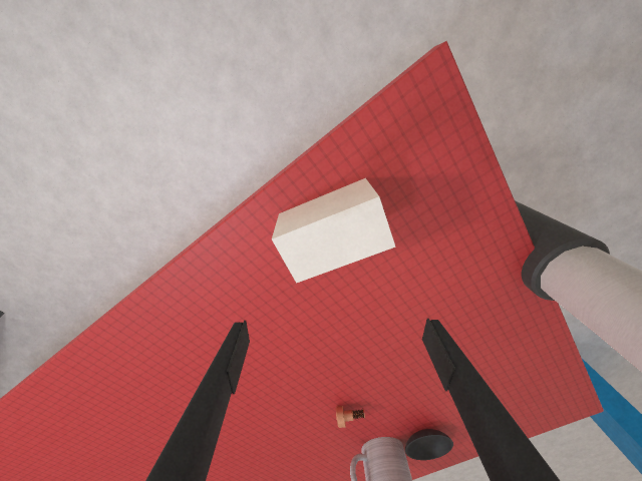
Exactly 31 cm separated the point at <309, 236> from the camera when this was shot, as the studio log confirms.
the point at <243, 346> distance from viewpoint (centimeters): 18.4
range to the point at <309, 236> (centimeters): 31
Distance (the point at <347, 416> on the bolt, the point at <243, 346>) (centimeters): 51.3
